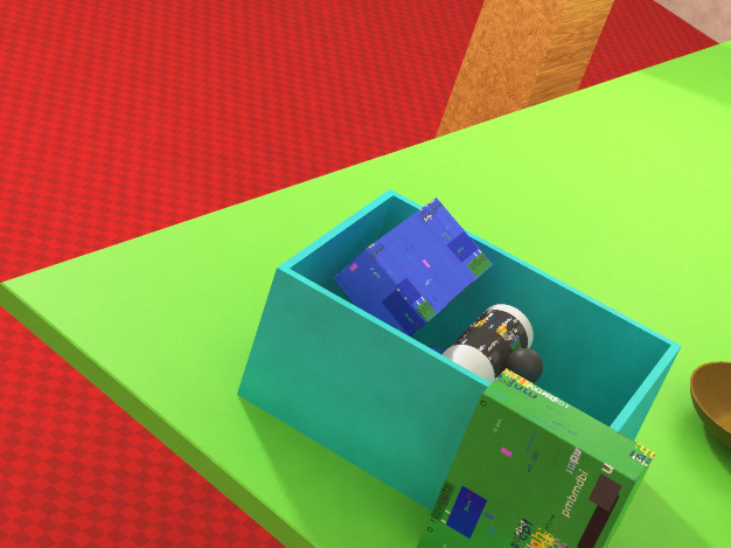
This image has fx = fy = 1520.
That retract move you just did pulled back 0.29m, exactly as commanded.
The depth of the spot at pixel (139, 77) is 3.98m.
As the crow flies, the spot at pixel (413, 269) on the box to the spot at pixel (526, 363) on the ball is 0.15m.
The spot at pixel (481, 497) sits 1.47m from the camera.
